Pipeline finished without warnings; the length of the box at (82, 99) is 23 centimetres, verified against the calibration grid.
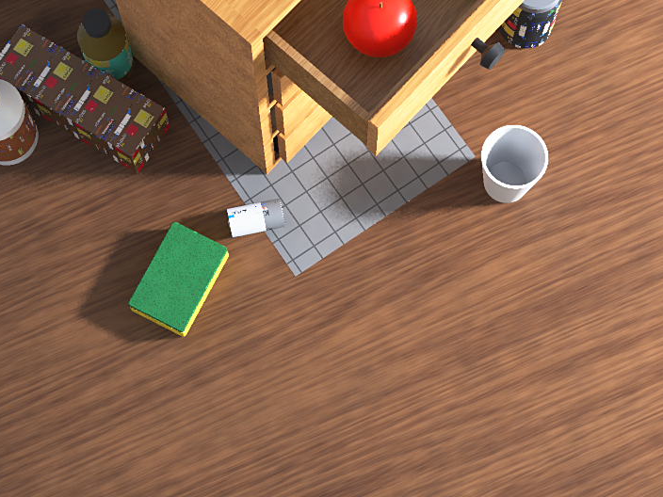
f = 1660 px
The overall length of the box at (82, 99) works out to 23 centimetres.
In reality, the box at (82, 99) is 9 centimetres wide.
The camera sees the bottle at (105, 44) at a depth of 206 centimetres.
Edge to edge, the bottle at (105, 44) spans 7 centimetres.
